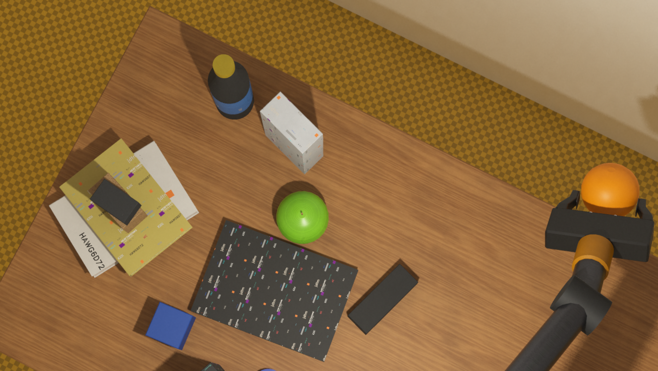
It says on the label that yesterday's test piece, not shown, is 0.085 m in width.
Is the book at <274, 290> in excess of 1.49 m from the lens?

yes

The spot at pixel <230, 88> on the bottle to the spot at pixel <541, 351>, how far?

about 0.59 m

